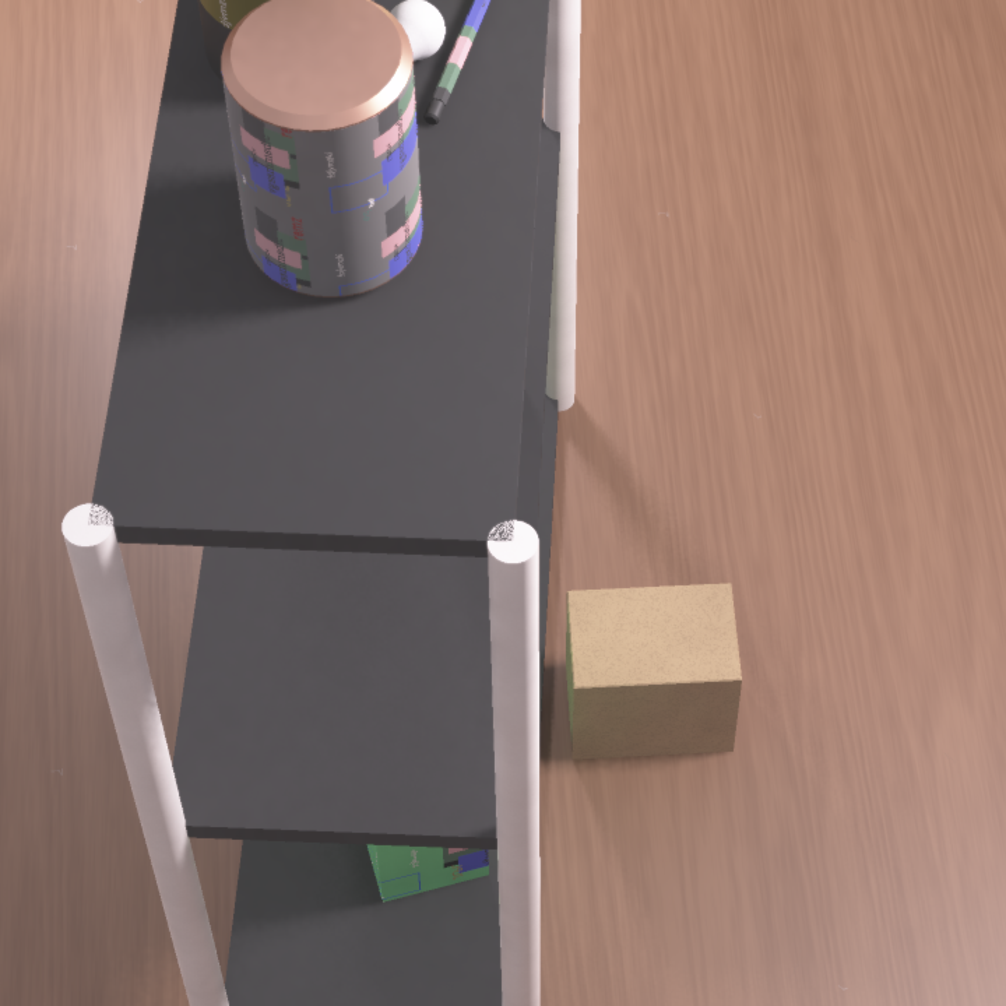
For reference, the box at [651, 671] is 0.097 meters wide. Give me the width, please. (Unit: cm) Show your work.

True size = 9.7 cm (from the question)
No estimate is needed, so the answer is 9.7 cm.
